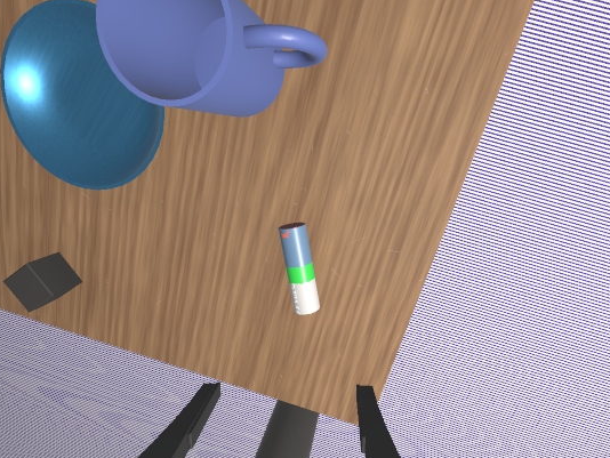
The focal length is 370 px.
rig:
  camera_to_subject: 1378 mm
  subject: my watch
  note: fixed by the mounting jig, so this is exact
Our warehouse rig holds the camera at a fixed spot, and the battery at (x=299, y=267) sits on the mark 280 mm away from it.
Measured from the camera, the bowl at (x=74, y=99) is 303 mm away.
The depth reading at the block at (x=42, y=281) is 316 mm.
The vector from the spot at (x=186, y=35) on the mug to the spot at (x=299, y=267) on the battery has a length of 175 mm.
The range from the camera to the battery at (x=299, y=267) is 280 mm.
